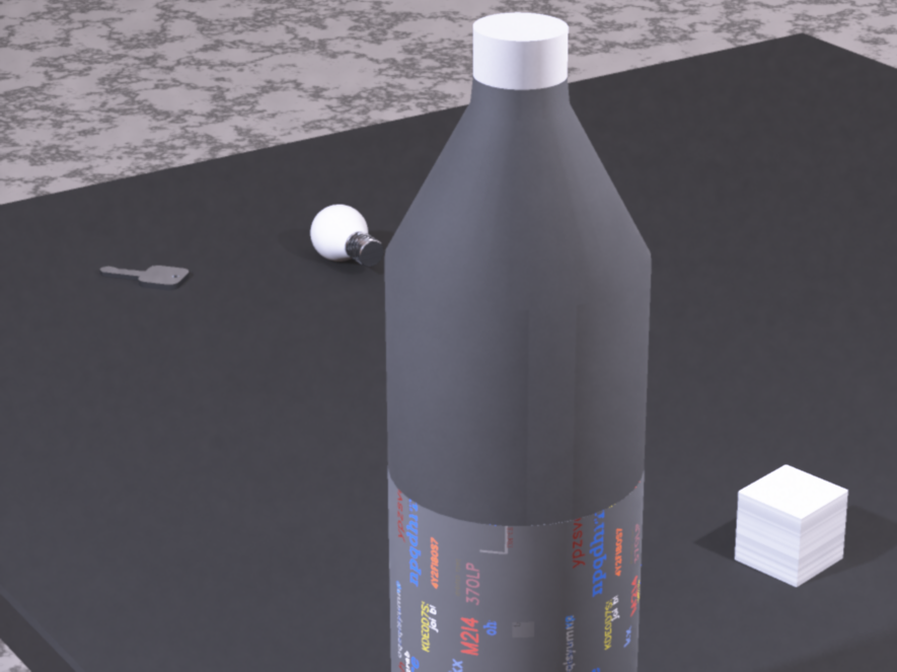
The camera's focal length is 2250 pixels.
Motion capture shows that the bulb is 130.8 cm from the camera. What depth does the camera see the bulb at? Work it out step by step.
Distance from the camera = 130.8 cm (as stated)
Answer: 130.8 cm
